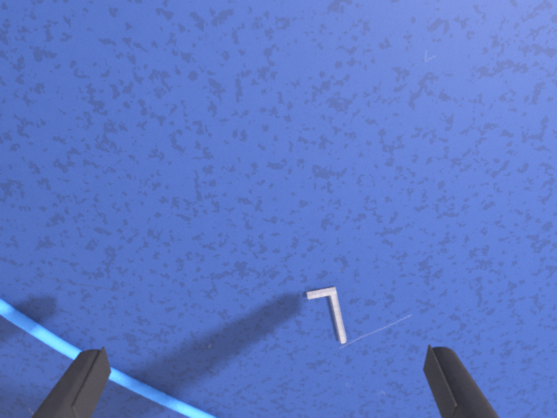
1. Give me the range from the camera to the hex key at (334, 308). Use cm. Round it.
19 centimetres
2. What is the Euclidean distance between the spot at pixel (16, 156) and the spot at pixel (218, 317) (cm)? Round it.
11 centimetres
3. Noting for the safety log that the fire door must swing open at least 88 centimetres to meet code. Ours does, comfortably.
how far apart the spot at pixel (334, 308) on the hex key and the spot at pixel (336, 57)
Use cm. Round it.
11 centimetres
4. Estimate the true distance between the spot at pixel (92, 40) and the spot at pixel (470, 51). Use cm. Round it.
13 centimetres
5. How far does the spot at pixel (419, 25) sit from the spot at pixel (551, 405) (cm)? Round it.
22 centimetres
